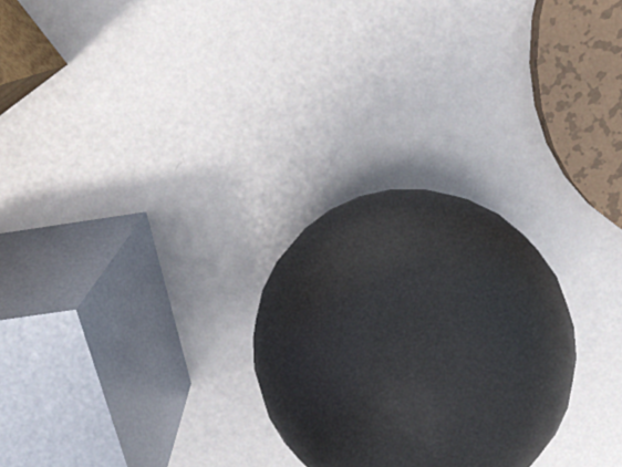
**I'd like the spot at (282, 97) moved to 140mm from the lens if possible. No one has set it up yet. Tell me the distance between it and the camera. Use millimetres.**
approximately 112mm

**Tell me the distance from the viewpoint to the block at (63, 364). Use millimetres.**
approximately 85mm

